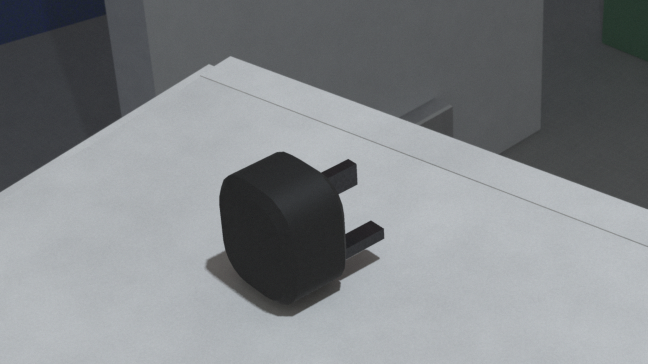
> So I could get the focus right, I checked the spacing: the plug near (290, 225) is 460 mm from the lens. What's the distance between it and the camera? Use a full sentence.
The camera is separated from the plug near (290, 225) by 460 mm.
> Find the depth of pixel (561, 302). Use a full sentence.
The camera sees pixel (561, 302) at a depth of 477 mm.
